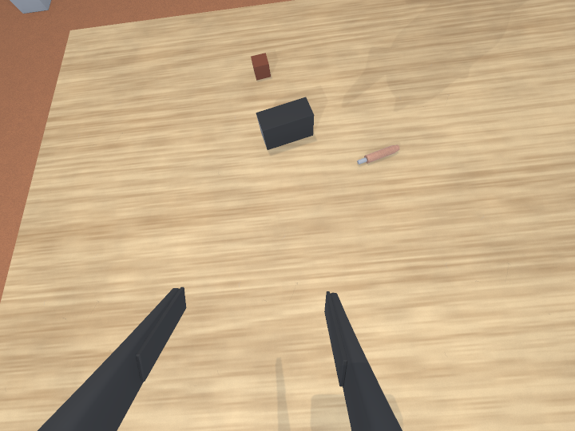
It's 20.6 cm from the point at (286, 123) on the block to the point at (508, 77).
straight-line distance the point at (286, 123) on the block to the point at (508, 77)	20.6 cm
